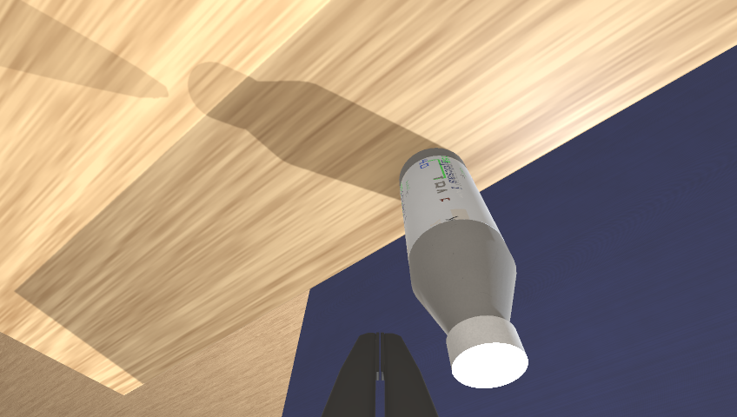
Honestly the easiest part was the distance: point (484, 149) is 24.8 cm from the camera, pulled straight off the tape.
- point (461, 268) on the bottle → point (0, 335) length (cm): 246.6
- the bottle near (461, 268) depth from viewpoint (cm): 15
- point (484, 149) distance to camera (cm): 24.8
